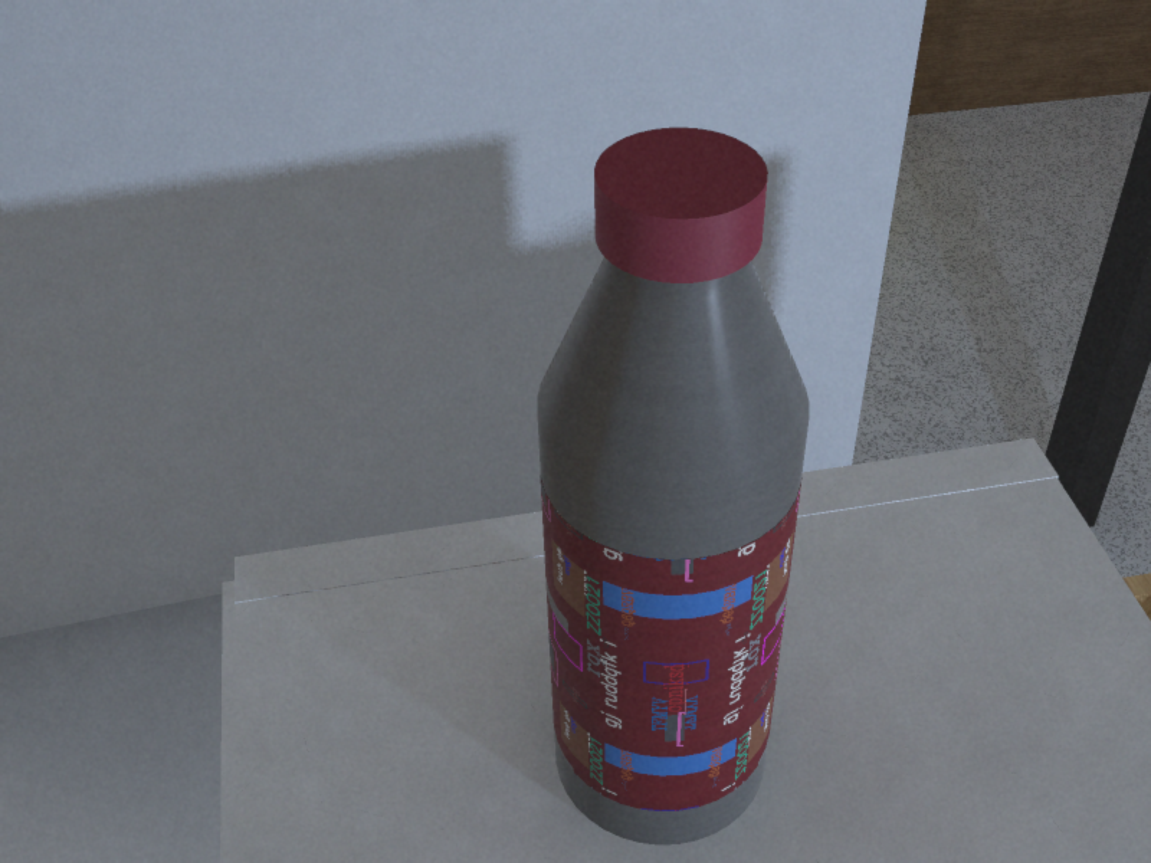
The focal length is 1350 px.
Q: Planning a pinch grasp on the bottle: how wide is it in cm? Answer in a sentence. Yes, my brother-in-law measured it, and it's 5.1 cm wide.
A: The width across the bottle works out to 5.1 centimeters.
